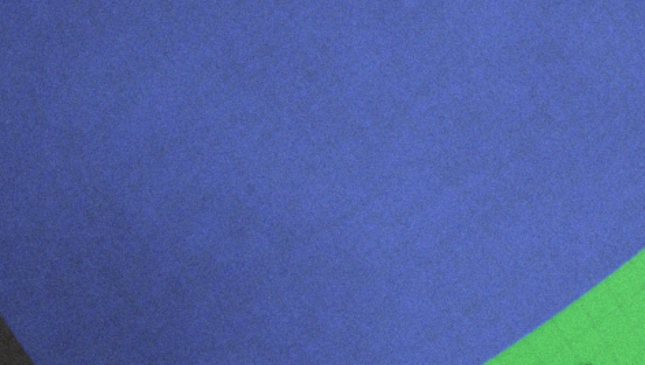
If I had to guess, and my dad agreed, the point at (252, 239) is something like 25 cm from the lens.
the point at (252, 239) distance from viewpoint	25.5 cm.
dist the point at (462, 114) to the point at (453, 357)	13 cm.
